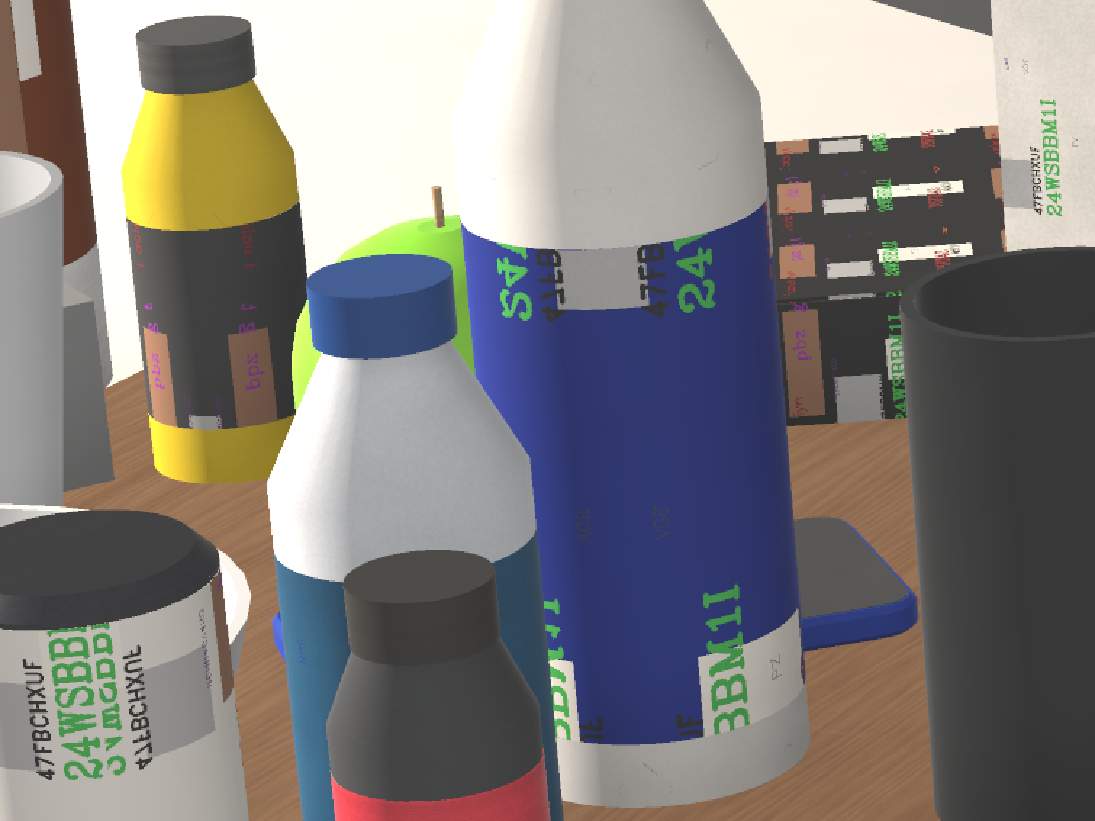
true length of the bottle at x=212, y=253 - 12 cm
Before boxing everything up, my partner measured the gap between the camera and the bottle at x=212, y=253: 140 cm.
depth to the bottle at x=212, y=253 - 140 cm
